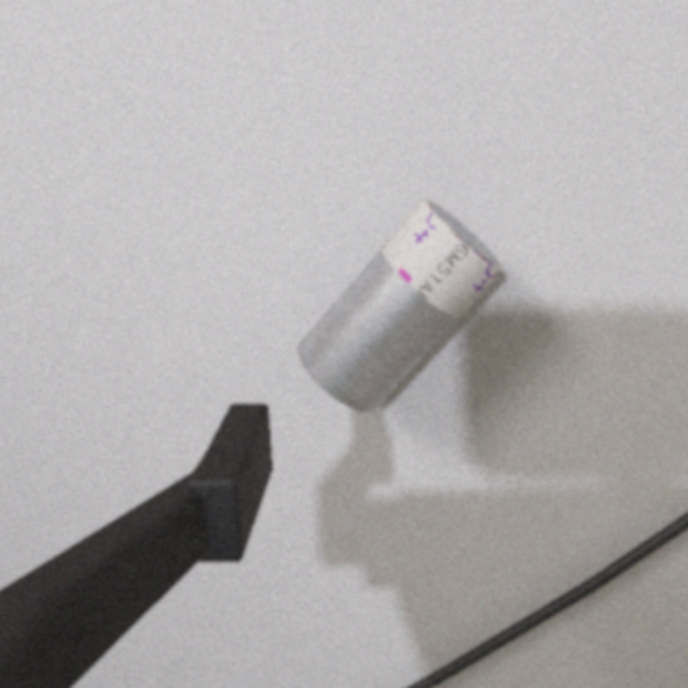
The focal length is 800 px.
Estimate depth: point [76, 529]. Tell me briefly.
Somewhere near 0.246 metres.
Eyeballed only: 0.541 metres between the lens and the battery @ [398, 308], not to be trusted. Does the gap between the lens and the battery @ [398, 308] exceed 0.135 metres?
Yes.
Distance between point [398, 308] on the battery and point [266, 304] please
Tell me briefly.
Estimated: 0.044 metres.
